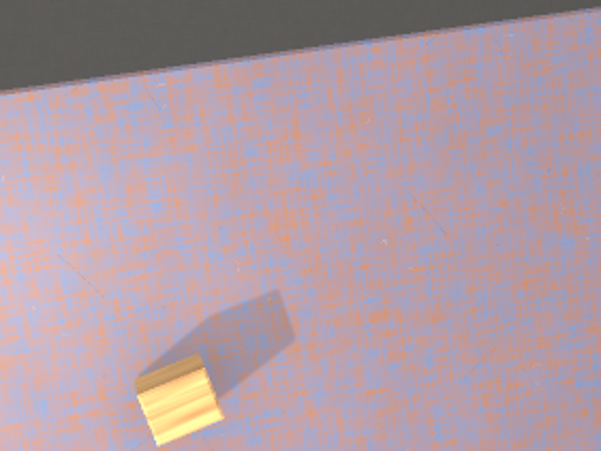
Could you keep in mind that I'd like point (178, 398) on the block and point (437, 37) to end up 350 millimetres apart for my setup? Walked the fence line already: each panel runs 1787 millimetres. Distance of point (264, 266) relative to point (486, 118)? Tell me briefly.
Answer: About 133 millimetres apart.
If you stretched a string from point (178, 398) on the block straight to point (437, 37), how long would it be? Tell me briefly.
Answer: Just about 212 millimetres.
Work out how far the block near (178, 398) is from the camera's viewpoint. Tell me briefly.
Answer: Looks like 389 millimetres.
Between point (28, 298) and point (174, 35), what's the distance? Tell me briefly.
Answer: It comes to 793 millimetres.
